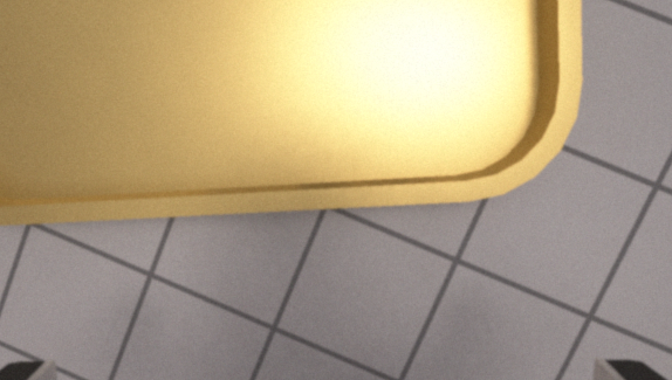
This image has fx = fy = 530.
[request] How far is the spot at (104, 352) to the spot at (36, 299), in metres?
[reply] The distance is about 0.034 m.
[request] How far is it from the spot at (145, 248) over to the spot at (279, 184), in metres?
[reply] Roughly 0.059 m in a straight line.
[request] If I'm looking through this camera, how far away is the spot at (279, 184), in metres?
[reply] Somewhere near 0.193 m.
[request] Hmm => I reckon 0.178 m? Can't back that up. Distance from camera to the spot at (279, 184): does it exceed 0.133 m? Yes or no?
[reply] Yes.
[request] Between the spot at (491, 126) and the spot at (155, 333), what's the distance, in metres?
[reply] My estimate is 0.15 m.
